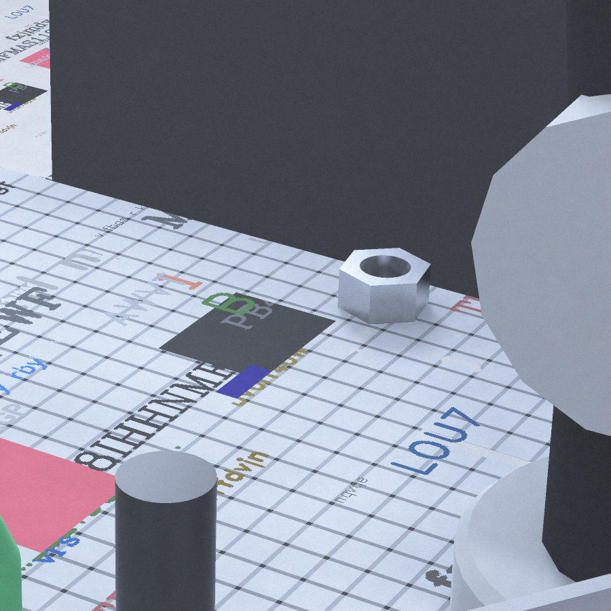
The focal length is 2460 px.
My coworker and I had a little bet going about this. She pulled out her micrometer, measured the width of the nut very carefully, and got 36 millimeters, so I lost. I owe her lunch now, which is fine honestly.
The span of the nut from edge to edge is 36 millimeters.
